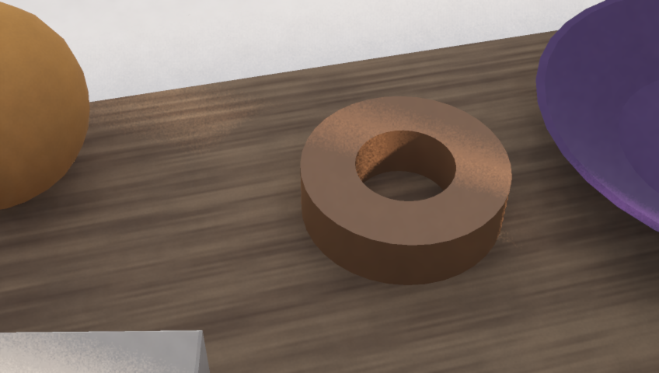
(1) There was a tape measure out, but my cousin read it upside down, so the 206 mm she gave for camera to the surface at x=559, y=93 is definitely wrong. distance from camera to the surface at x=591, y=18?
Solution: 325 mm
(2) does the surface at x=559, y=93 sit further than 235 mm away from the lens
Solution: yes
